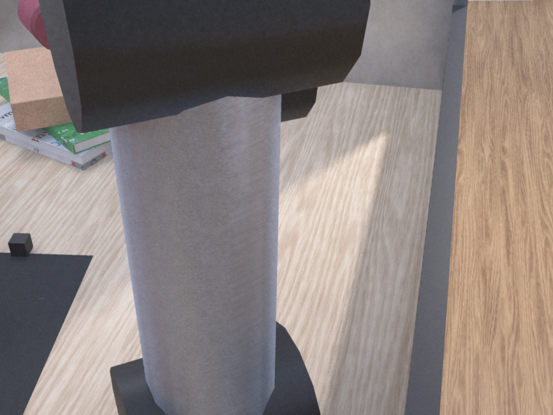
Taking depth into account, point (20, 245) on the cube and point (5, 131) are 268 millimetres apart.
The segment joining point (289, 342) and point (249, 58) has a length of 243 millimetres.
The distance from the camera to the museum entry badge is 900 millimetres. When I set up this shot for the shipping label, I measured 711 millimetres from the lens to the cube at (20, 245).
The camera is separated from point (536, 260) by 1800 millimetres.
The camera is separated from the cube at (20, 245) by 711 millimetres.
